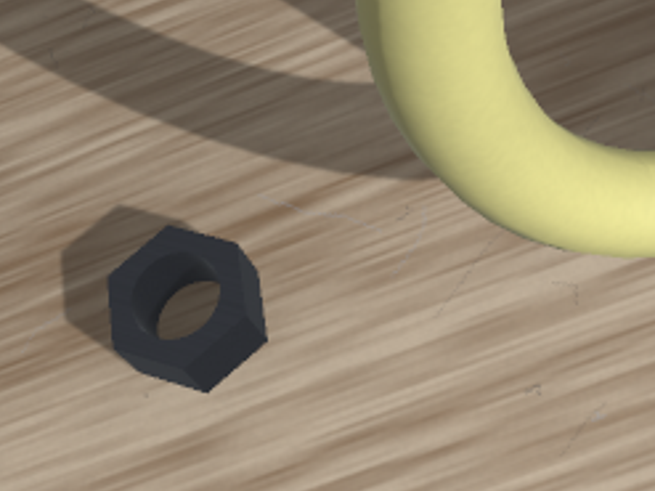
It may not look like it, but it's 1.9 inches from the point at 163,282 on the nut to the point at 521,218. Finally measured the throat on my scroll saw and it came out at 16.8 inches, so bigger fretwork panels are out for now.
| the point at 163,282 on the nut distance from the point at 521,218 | 1.9 inches |
